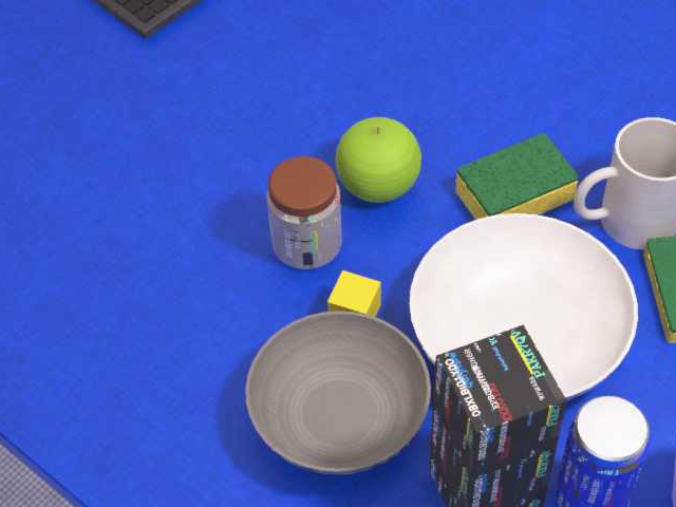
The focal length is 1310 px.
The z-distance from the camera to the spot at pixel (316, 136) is 134.1 centimeters.
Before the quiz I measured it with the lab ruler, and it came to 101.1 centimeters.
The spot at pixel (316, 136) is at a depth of 101.1 centimeters.
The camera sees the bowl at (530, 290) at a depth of 91.6 centimeters.
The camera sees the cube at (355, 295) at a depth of 88.9 centimeters.
